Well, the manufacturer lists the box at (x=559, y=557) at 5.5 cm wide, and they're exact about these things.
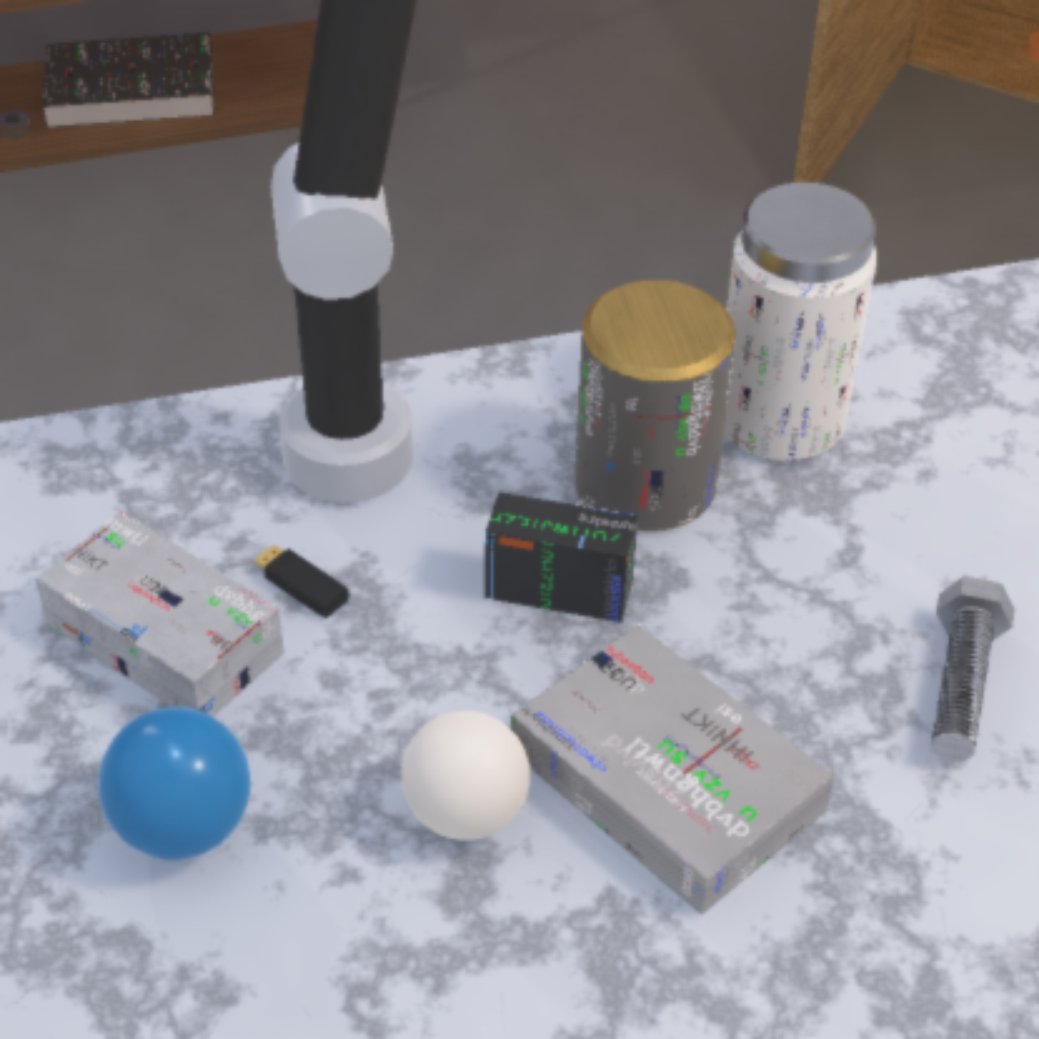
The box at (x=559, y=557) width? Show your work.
Real size = 5.5 cm (from the question)
Answer: 5.5 cm
